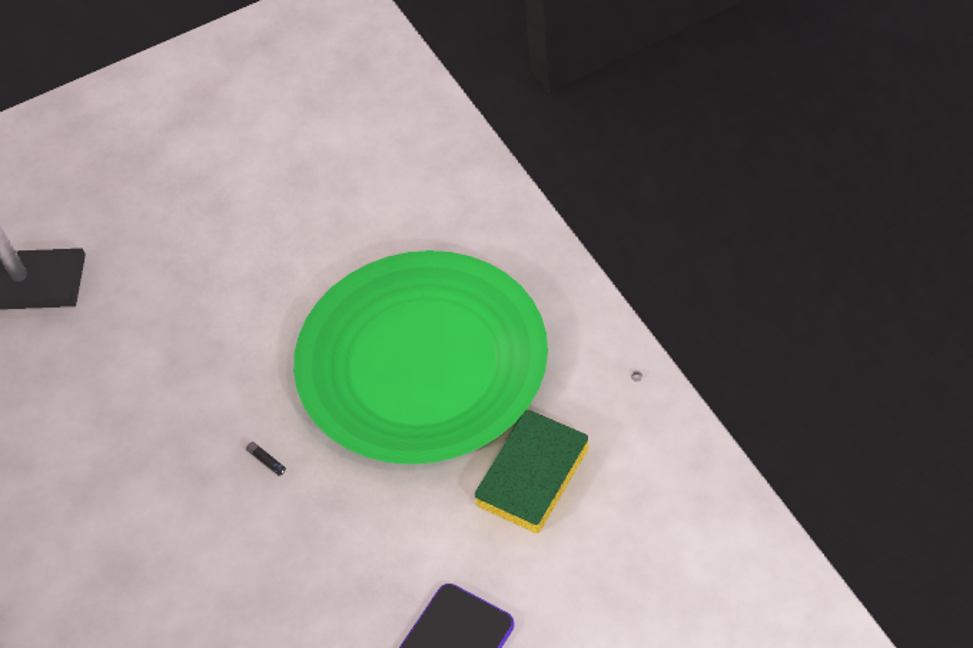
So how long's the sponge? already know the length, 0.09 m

0.09 m

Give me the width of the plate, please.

0.21 m

